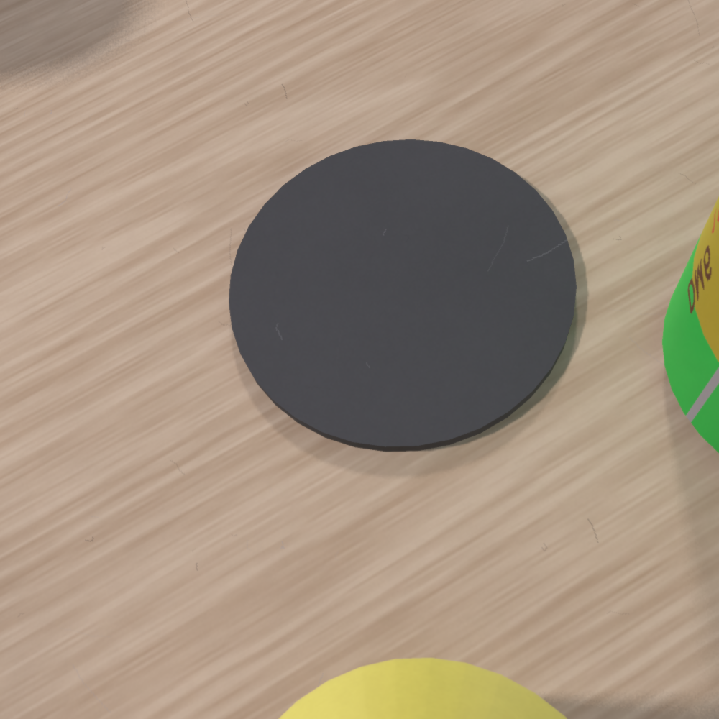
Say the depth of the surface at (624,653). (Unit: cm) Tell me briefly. Approximately 19 centimeters.
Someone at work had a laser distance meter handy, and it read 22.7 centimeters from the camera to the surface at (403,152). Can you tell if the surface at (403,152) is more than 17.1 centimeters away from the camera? yes
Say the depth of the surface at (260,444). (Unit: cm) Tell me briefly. It's 20.3 centimeters away.
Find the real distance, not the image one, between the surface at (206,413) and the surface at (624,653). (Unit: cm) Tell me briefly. I get 10.5 centimeters.
